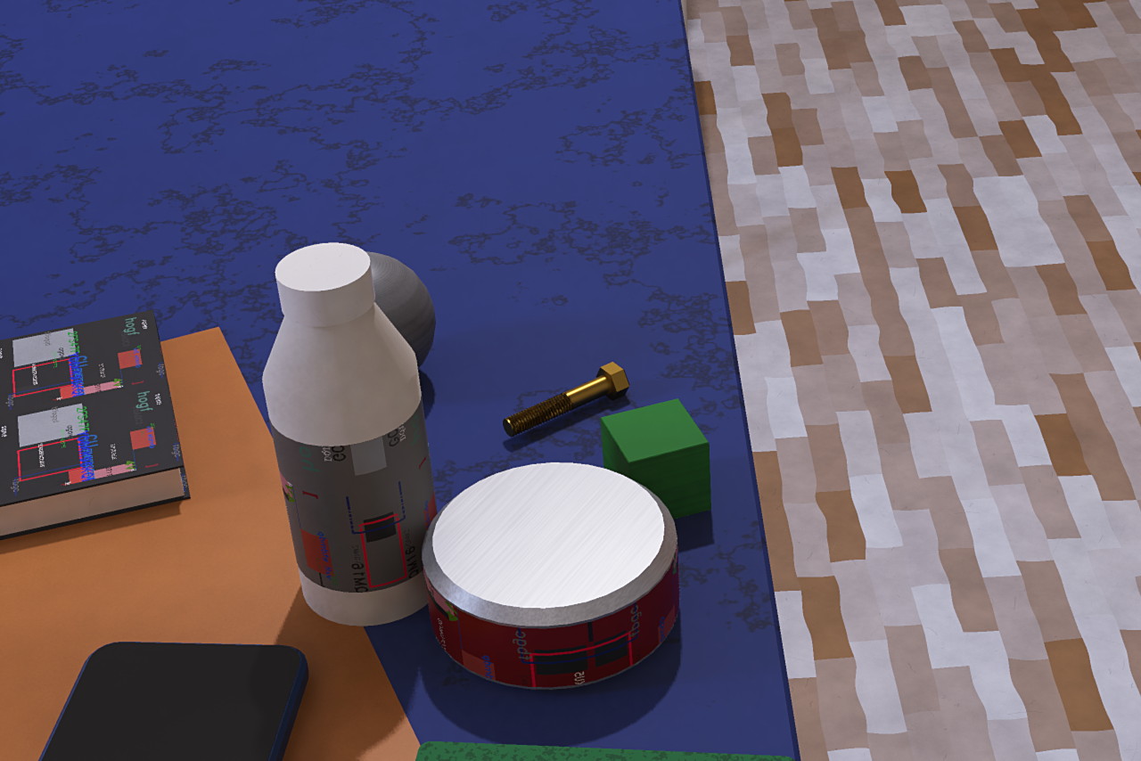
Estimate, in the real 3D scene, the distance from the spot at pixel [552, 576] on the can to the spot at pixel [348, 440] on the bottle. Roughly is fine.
I get 8 cm.

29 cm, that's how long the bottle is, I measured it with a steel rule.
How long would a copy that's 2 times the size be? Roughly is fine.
Going by the figure you gave, it's 58 cm.

